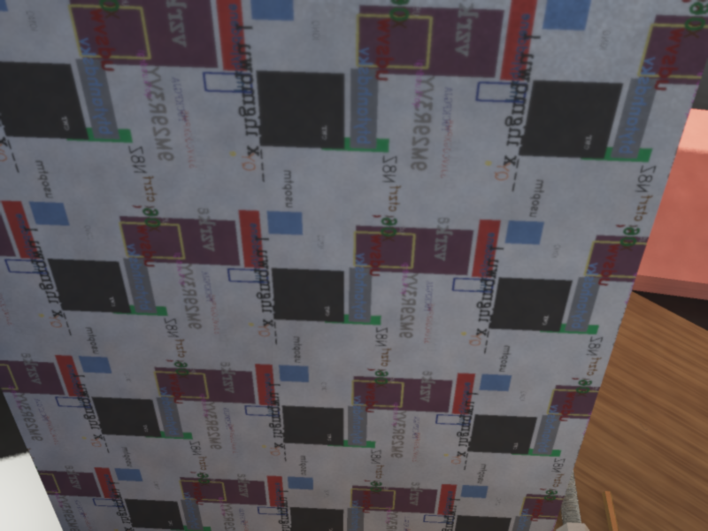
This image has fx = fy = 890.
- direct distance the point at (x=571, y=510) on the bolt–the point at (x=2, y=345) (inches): 9.4
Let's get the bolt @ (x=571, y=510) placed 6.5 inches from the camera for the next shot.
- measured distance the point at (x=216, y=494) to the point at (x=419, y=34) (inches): 8.1
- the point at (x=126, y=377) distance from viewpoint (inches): 11.3
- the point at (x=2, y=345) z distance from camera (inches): 11
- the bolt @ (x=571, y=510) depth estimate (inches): 14.8
